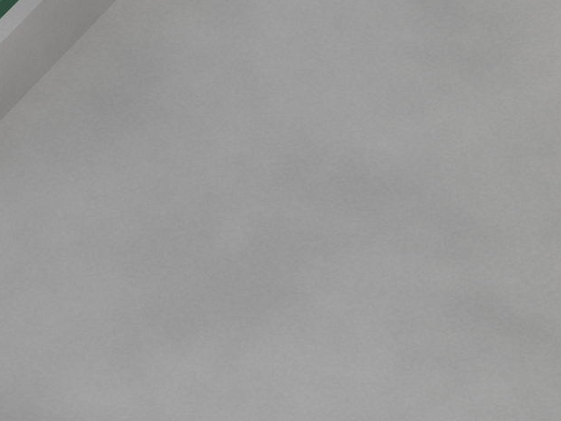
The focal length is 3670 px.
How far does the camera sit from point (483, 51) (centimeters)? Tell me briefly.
Depth: 91.4cm.
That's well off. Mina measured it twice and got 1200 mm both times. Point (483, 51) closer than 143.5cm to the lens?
Yes.
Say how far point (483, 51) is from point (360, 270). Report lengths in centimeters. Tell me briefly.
It comes to 10cm.
